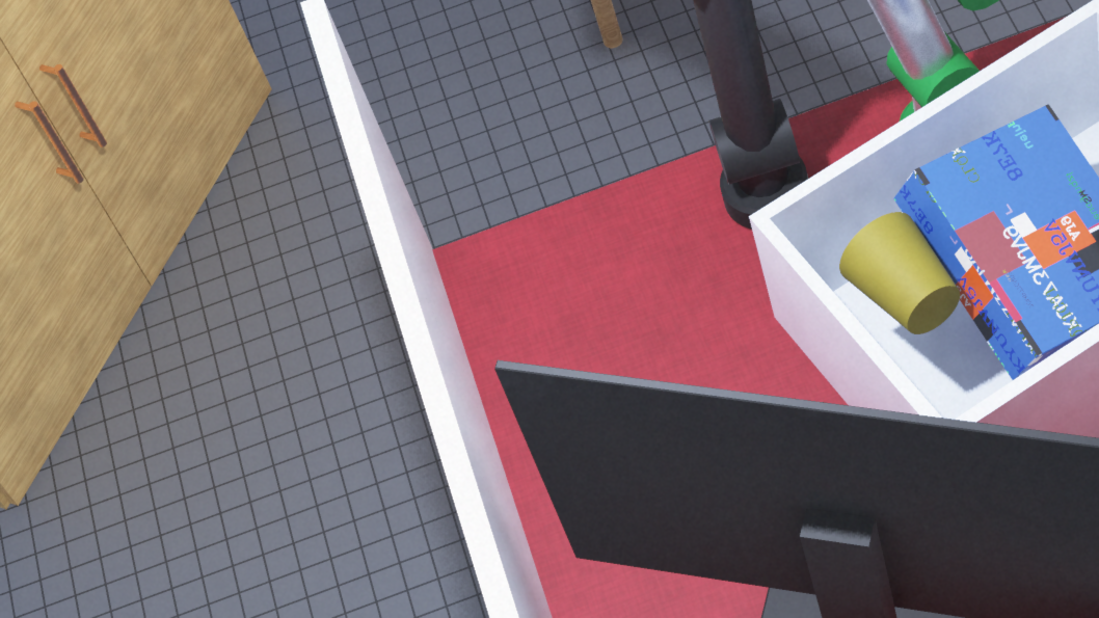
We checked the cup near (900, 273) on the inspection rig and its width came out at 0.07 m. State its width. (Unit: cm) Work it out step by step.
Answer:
Physical size ≈ 7.0 cm (given)
No estimate is needed, so the answer is 7.0 cm.
